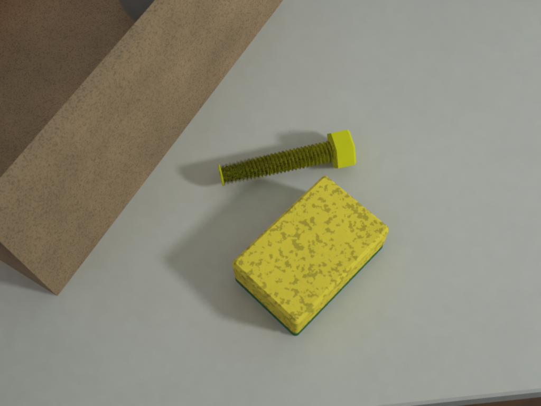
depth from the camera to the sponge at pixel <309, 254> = 15.7 inches
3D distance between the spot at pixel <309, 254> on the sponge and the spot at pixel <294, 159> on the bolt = 3 inches
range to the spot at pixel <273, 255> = 15.7 inches
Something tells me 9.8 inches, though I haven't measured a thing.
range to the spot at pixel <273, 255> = 15.7 inches
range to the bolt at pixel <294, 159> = 17.5 inches
